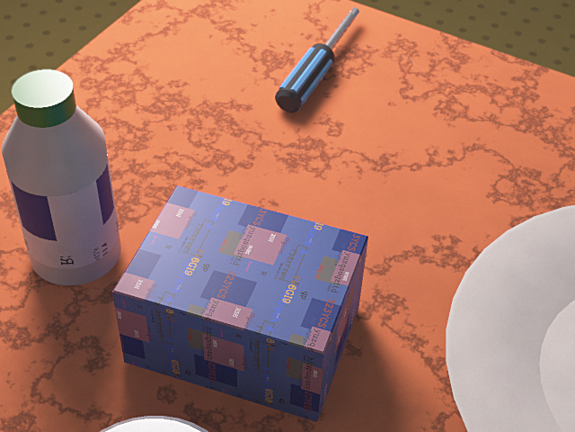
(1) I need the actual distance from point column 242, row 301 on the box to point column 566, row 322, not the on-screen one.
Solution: My estimate is 193 millimetres.
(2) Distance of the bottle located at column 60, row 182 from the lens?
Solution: Close to 480 millimetres.
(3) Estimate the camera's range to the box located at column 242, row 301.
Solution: Somewhere near 457 millimetres.
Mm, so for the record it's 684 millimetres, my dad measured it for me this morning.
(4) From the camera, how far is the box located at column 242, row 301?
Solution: You said it's 684 millimetres.
